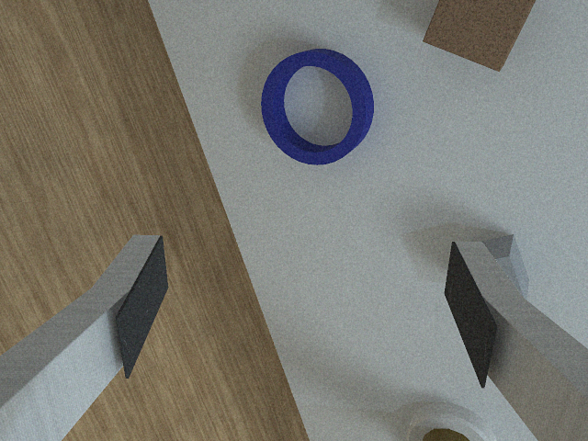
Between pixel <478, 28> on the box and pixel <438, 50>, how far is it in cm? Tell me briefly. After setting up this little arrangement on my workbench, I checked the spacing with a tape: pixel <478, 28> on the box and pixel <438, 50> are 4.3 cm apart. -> Using the given value, 4.3 cm.
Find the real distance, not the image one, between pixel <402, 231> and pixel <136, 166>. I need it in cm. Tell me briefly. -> Straight line: 38.6 cm.
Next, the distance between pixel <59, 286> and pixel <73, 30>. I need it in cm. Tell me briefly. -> I get 29.2 cm.
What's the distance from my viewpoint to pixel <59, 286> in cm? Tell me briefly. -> Depth: 55.4 cm.
